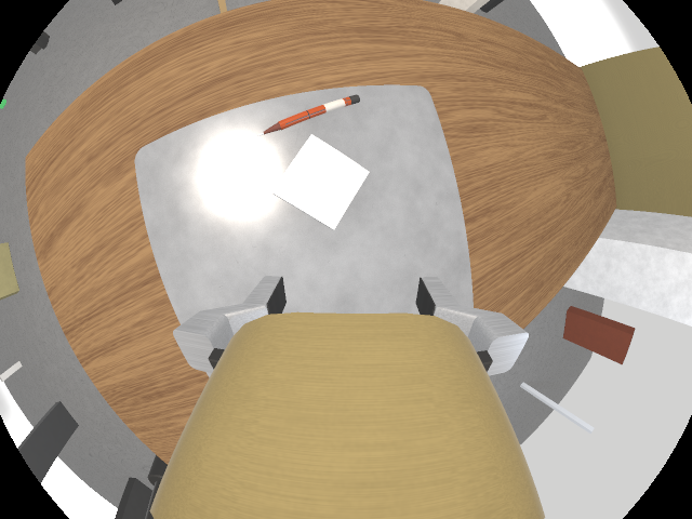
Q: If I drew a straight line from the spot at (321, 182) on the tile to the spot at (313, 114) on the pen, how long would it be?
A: about 0.067 m
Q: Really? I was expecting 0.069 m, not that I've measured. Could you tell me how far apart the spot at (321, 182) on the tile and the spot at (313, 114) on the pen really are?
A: about 0.067 m
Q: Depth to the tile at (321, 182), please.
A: about 0.199 m
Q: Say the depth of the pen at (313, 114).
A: about 0.186 m
